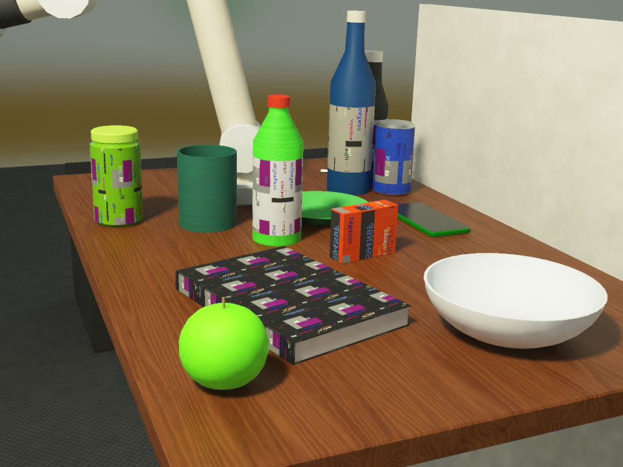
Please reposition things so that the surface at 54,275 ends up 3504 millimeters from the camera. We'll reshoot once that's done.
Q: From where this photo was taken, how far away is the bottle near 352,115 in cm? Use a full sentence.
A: The camera sees the bottle near 352,115 at a depth of 129.3 cm.
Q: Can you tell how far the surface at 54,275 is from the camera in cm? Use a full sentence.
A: Seen from the camera, the surface at 54,275 lies at a depth of 340.8 cm.
